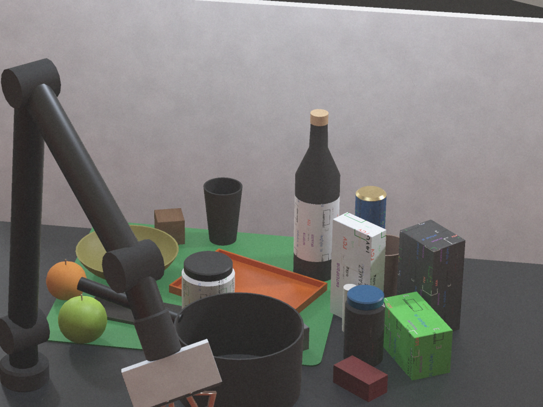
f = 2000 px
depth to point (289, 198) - 3.85 meters.
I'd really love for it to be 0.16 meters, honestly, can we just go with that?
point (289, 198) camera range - 3.85 meters.
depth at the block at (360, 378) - 3.09 meters.
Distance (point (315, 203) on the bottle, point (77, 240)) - 0.46 meters.
